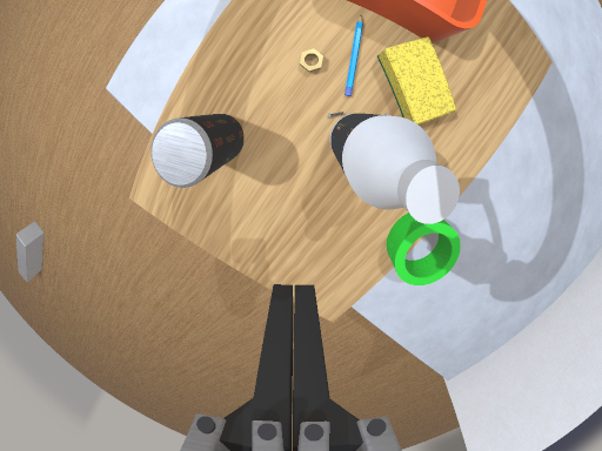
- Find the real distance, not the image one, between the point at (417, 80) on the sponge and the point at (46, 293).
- 3004 millimetres
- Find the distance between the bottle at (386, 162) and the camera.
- 136 millimetres
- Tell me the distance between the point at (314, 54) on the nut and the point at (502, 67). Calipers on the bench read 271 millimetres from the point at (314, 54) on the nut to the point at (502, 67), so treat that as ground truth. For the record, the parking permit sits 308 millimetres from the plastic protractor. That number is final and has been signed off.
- 271 millimetres
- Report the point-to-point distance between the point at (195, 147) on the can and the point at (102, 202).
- 1222 millimetres
